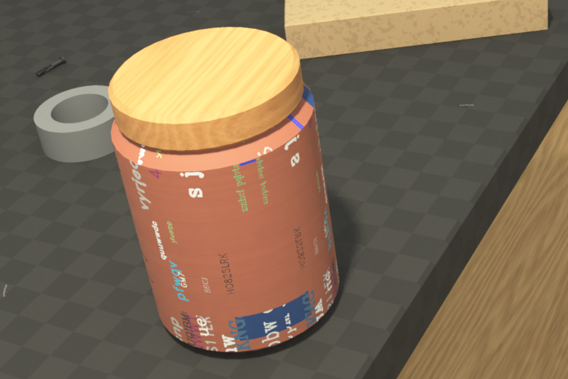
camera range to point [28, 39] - 725 millimetres.
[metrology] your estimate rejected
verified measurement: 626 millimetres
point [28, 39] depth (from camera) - 626 millimetres.
